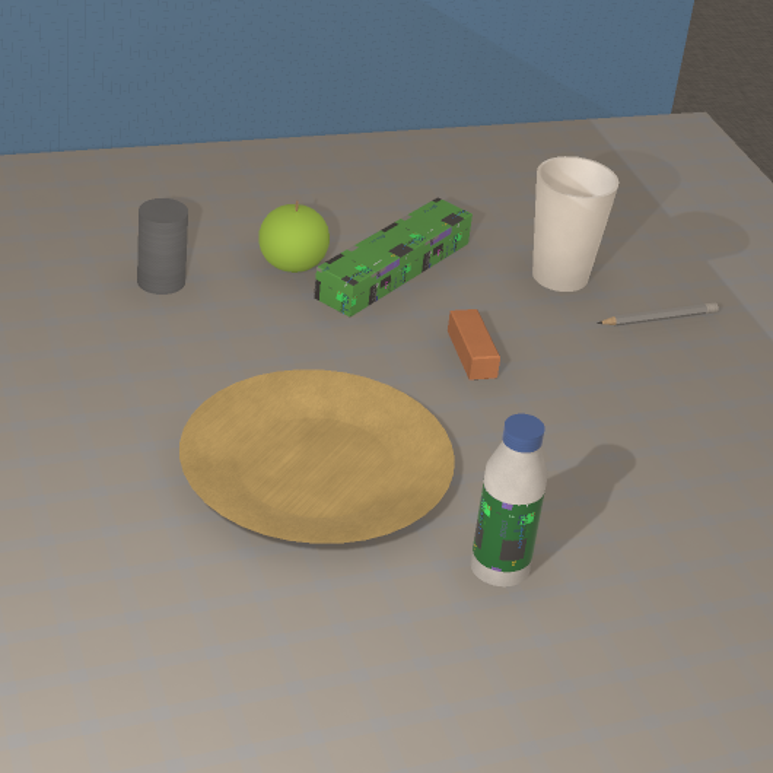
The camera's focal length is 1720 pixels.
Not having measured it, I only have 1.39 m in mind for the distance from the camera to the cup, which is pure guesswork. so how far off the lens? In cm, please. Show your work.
Actual size ~ 6.6 cm
Edge pixels: (535, 221), (604, 226)
Size in pixels = sqrt((604 - 535)**2 + (226 - 221)**2) = 69 px
Depth = focal length * actual size / size in pixels = 1720 * 6.6 / 69 = 164.5 cm
